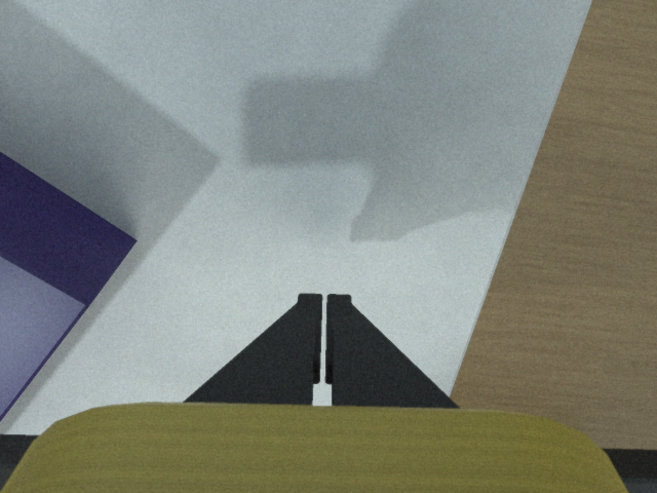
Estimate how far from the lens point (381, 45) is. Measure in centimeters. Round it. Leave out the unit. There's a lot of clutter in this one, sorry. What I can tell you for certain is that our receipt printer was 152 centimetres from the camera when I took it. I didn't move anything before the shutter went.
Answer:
11
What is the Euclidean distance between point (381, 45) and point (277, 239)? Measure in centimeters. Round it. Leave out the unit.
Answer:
6
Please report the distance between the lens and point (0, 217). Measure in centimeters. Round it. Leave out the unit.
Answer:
10
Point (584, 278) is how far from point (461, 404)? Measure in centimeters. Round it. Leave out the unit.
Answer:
48
